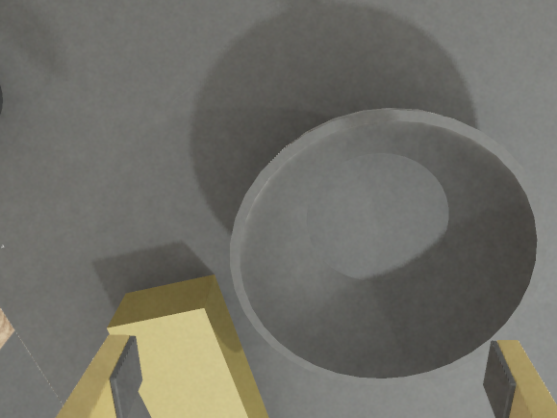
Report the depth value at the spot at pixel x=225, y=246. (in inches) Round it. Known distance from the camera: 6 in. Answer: 6 in
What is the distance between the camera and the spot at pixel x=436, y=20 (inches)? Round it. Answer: 5 in
